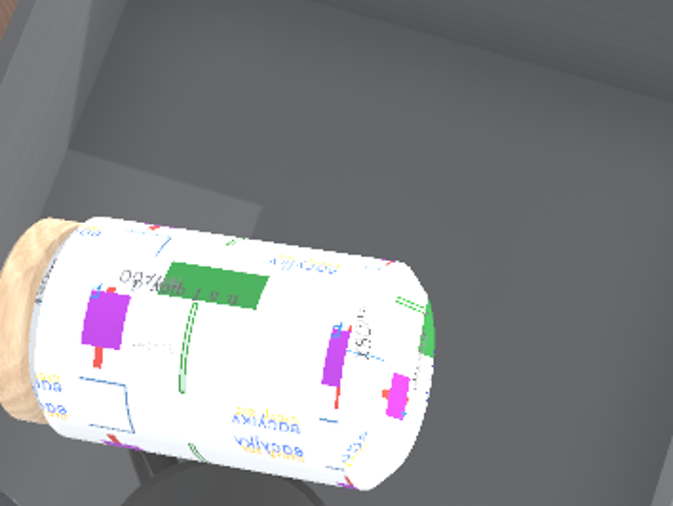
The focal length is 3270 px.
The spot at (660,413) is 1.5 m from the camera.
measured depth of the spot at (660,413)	1.5 m
